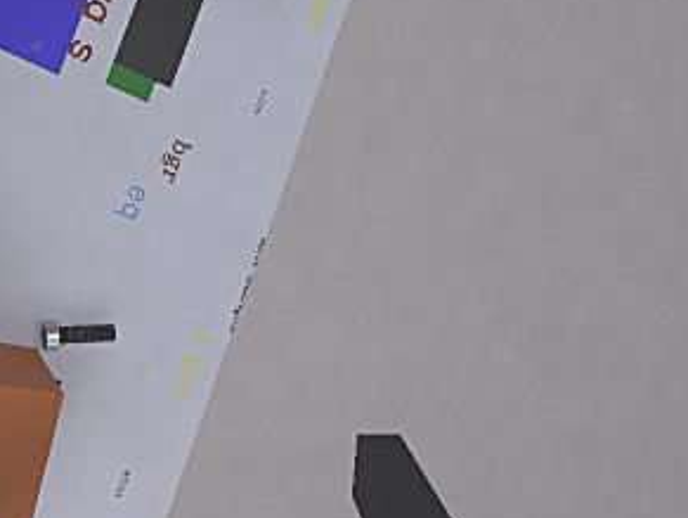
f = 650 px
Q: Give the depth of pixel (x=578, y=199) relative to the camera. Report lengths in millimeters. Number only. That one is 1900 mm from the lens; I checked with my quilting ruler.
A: 1900
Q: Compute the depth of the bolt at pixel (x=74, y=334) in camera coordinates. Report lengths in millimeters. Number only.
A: 336
